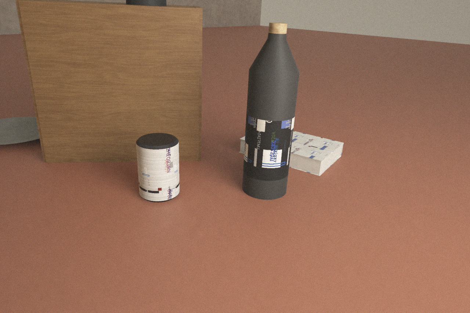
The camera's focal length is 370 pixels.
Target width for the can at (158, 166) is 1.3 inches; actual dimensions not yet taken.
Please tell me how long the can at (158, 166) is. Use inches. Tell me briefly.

close to 4.9 inches

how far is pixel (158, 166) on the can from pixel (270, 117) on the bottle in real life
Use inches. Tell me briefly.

approx 8.3 inches

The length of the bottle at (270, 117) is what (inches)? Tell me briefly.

Somewhere around 12.3 inches.

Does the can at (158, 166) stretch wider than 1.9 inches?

yes

